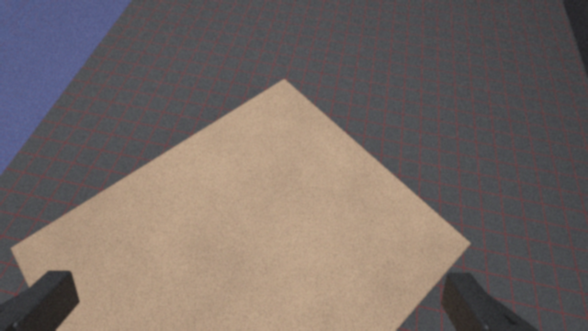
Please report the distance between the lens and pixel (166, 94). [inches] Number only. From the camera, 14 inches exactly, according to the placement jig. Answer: 14
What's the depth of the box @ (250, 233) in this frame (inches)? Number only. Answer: 9.3
